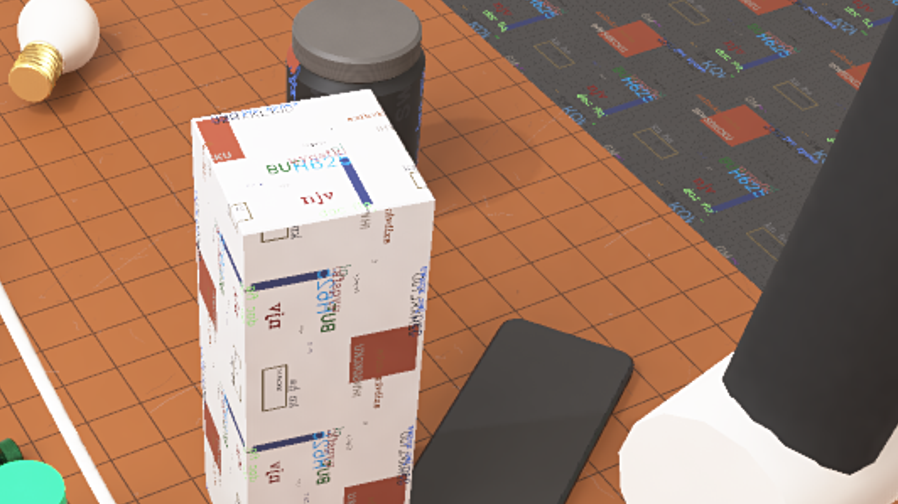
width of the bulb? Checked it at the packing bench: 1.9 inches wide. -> 1.9 inches.
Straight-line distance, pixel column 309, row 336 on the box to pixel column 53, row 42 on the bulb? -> Around 18.4 inches.
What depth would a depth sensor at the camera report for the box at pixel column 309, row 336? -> Around 28.6 inches.
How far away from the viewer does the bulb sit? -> Around 43.8 inches.
